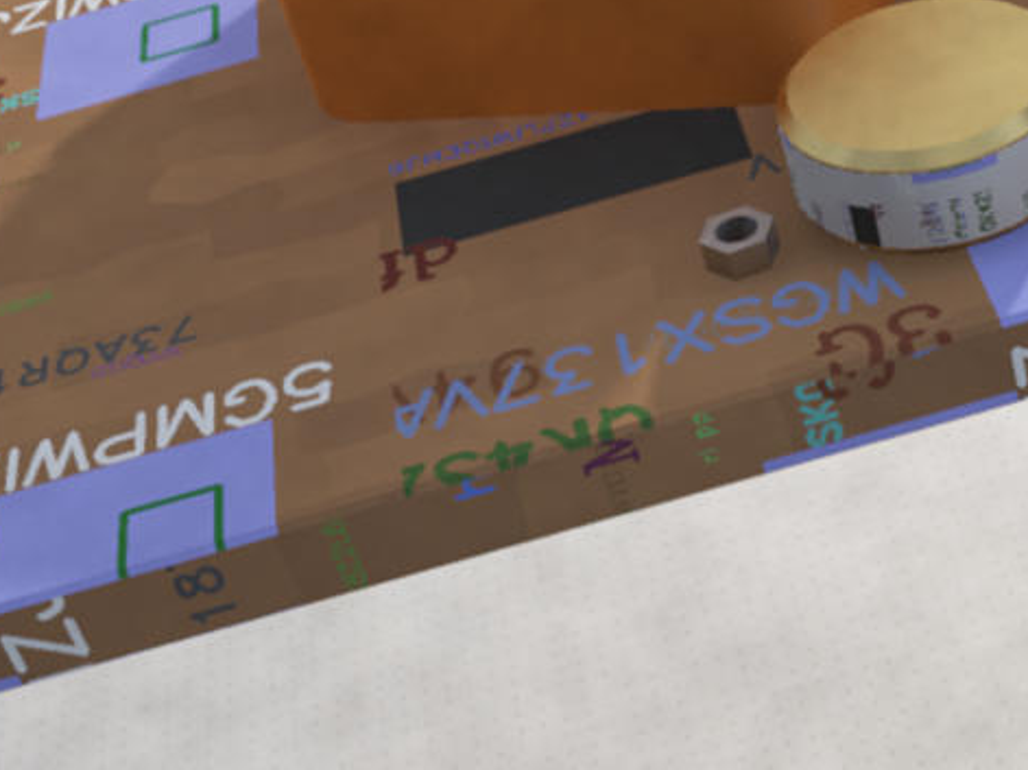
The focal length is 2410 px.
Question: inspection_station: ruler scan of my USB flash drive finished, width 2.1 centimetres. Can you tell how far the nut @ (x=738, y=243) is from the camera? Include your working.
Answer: Actual size ≈ 2.1 cm
Edges: (704, 255), (774, 232)
Size in the image = √((774 - 704)² + (255 - 232)²) = 74 px
Distance = focal length × actual size / size in the image = 2410 × 2.1 / 74 = 68.4 cm
